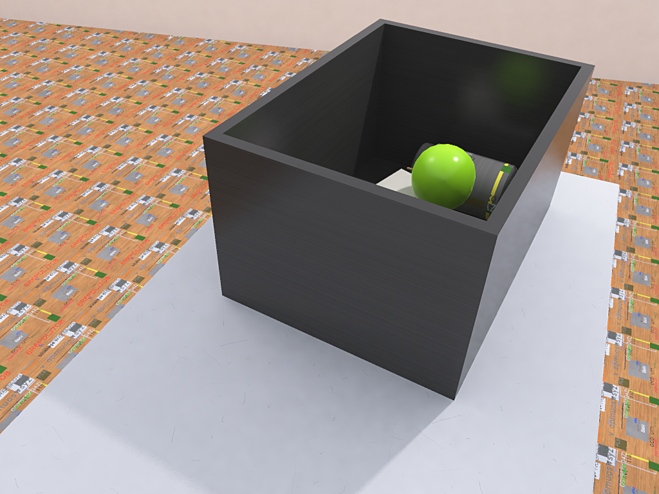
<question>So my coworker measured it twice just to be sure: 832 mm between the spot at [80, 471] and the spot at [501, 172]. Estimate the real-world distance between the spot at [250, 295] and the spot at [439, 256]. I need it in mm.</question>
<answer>I get 360 mm.</answer>
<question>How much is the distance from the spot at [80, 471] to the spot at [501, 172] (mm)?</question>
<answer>The stated value is 832 mm.</answer>
